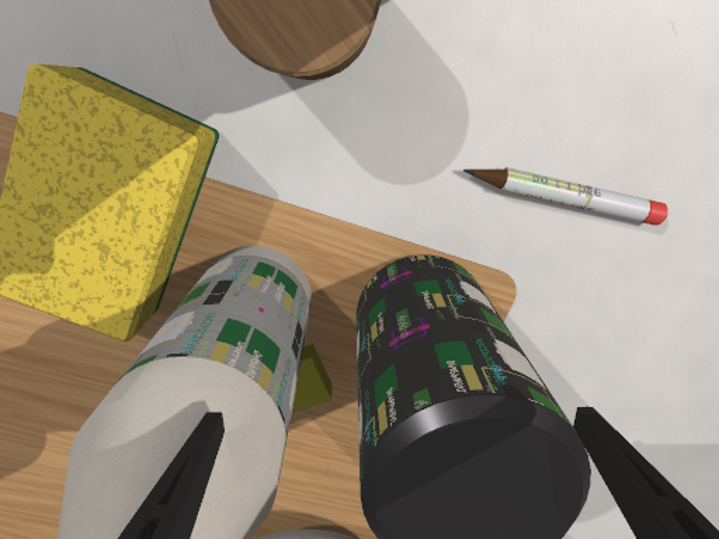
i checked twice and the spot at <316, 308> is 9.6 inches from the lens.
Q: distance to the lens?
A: 9.6 inches
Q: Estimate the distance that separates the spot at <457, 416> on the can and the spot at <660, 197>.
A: About 6.9 inches
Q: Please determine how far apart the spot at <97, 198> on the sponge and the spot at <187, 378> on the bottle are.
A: About 4 inches
